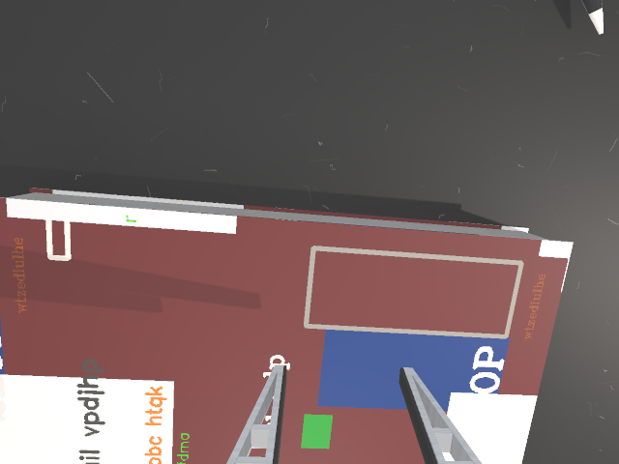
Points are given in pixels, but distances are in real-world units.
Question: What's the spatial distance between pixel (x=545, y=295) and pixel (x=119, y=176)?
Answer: 16.5 centimeters.

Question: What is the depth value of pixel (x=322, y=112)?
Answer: 14.9 centimeters.

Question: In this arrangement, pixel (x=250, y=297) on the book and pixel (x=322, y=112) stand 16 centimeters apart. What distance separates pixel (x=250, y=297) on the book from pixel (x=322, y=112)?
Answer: 16 centimeters.

